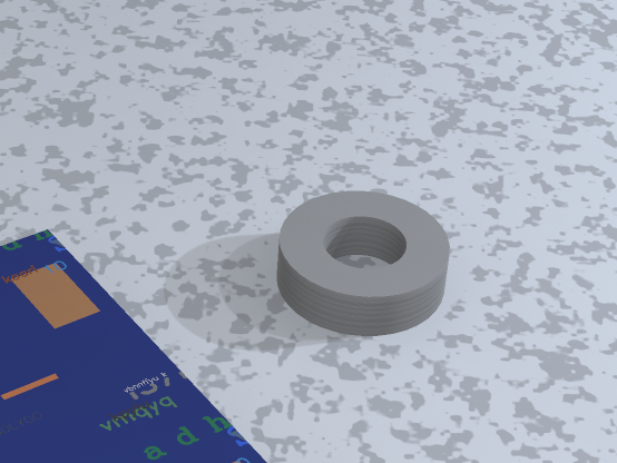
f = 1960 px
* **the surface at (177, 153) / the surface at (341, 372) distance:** 14.7 cm
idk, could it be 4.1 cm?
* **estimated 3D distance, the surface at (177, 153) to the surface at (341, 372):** 14.7 cm
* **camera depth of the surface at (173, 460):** 64.7 cm
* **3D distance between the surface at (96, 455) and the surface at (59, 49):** 27.3 cm
